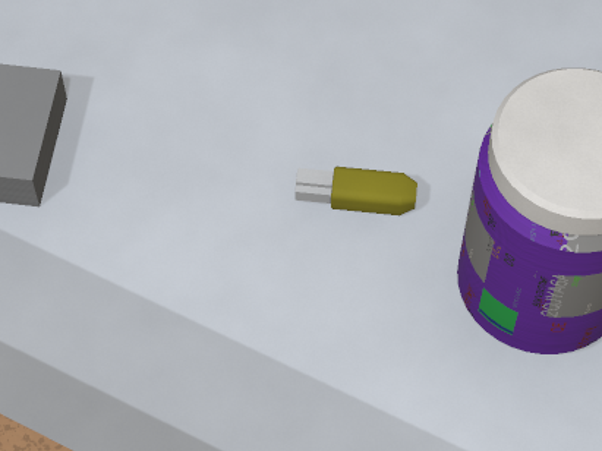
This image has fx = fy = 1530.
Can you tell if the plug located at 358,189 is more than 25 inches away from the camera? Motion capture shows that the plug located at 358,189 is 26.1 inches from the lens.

Yes.

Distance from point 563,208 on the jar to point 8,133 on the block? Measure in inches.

10.1

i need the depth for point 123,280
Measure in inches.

25.9

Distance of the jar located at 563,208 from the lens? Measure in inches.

21.3

